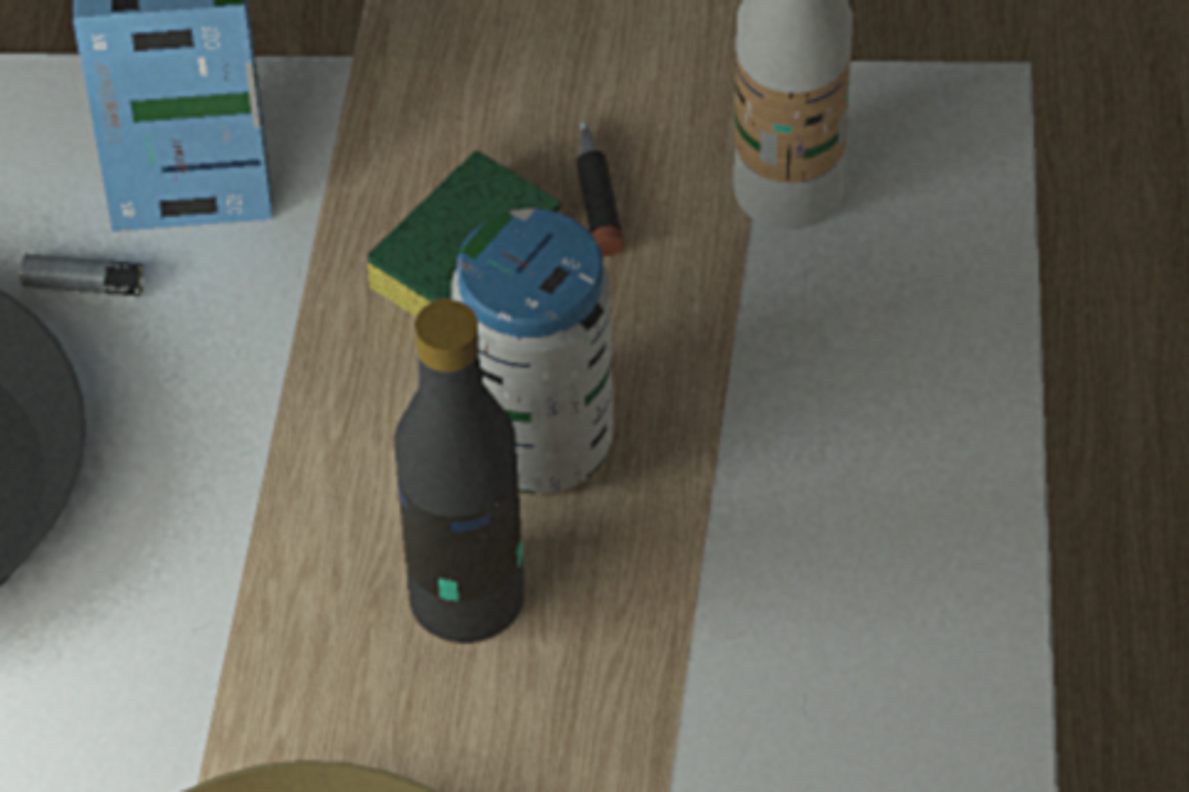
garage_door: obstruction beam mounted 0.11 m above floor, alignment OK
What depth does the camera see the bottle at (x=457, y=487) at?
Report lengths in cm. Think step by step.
Actual size ≈ 5.8 cm
Edges: (398, 474), (517, 467)
Size in the image = sqrt((517 - 398)^2 + (474 - 467)^2) = 119 px
Focal length ≈ 4200 px
Distance from the camera = focal length * actual size / size in the image = 4200 * 5.8 / 119 = 204.7 cm
